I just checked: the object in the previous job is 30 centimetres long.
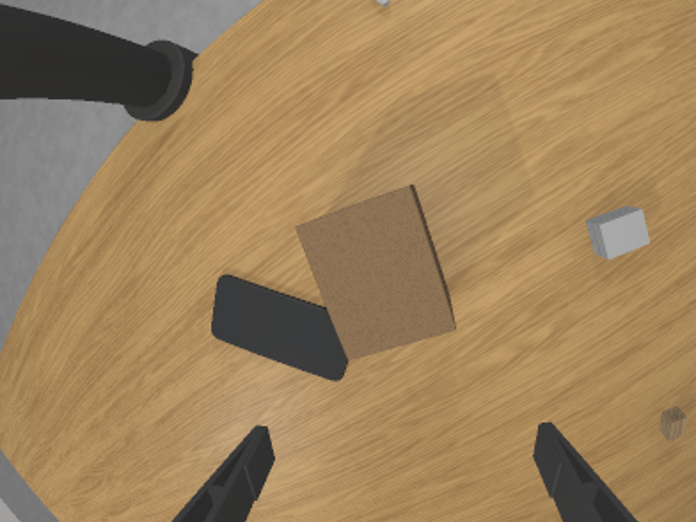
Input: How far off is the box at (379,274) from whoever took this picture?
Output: 26.9 centimetres.
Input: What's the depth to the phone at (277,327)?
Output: 38.9 centimetres.
